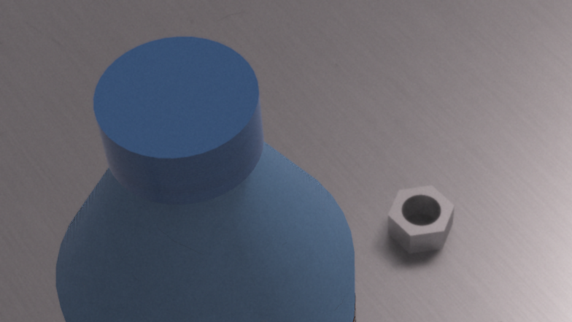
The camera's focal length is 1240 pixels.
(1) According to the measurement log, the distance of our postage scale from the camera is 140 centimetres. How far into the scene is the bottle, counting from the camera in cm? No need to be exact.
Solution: 24
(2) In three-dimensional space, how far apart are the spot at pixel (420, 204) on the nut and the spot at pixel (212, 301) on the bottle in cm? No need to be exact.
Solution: 18
